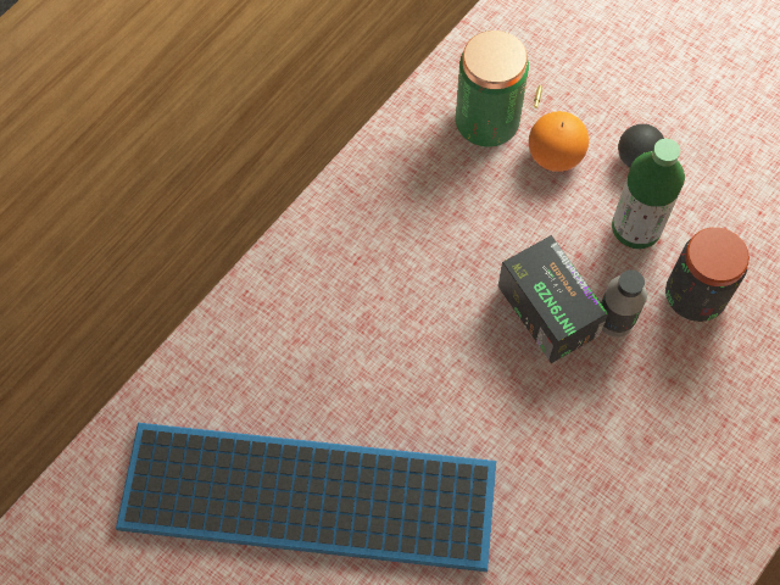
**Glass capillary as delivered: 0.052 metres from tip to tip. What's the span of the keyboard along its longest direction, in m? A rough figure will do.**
Roughly 0.4 metres at its longest.

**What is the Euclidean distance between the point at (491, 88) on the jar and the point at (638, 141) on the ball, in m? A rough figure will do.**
I'd say 0.2 metres.

